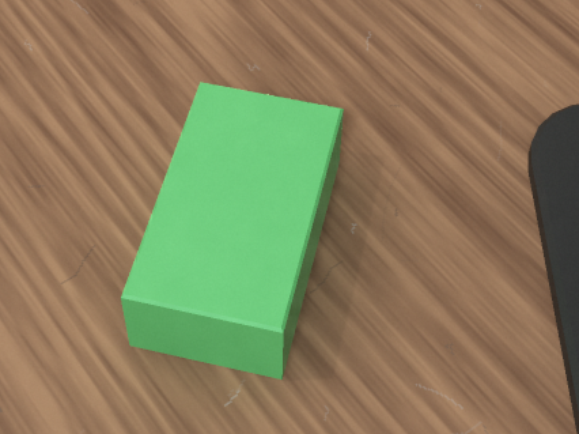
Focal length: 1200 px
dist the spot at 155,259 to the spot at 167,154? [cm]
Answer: 7
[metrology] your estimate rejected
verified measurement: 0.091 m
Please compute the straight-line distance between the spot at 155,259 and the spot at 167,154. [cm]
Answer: 9.1
